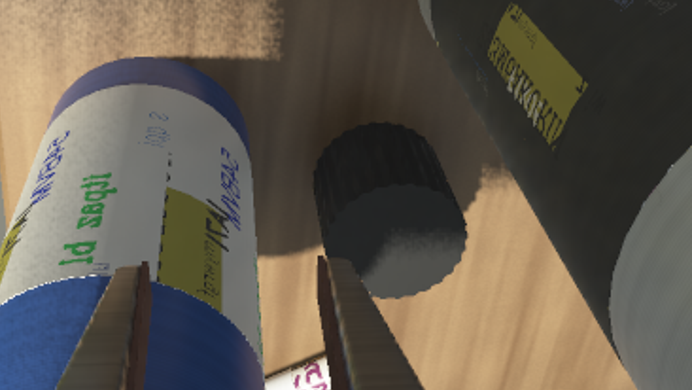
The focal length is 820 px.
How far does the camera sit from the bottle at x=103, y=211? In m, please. About 0.134 meters.
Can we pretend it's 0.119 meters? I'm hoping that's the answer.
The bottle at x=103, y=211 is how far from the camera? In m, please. About 0.134 meters.
